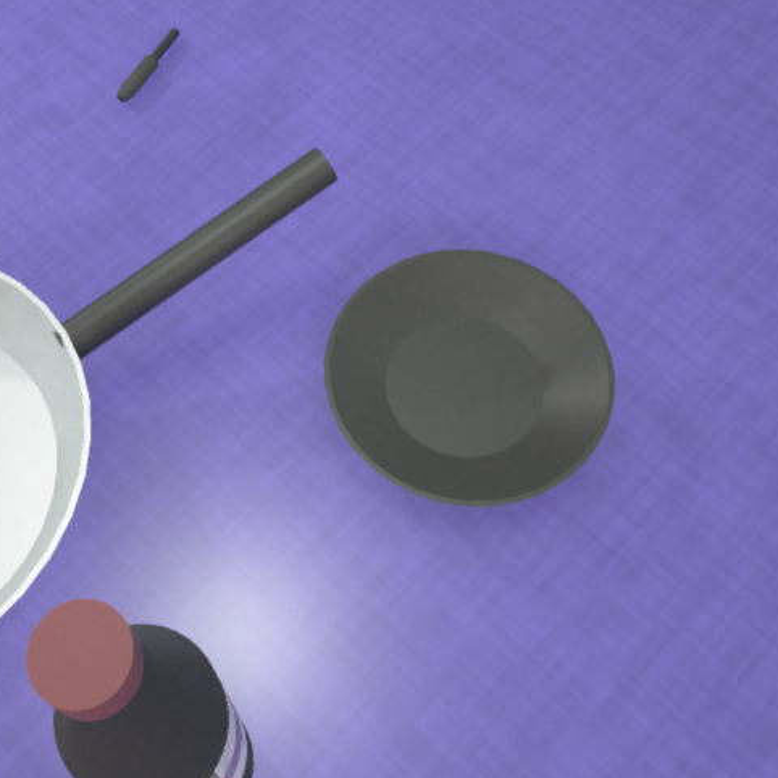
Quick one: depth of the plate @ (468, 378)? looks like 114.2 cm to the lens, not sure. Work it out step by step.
Actual size ≈ 14.8 cm
Edges: (325, 377), (614, 377)
Apparent size = 614 - 325 = 289 px
Focal length ≈ 1070 px
Depth = focal length · actual size / apparent size = 1070 · 14.8 / 289 = 54.8 cm
